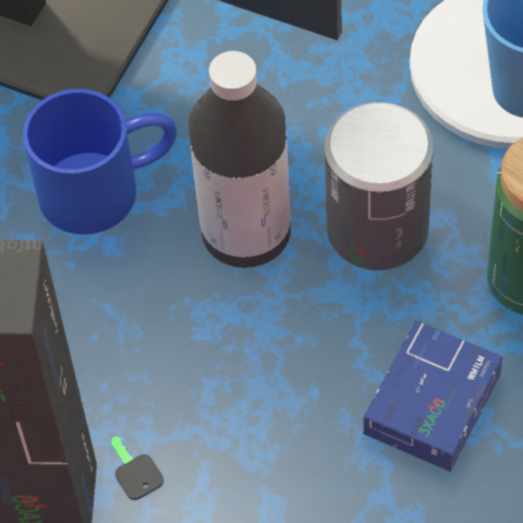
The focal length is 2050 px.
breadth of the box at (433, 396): 0.07 m
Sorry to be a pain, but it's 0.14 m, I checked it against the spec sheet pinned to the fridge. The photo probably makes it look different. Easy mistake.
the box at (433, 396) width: 0.14 m
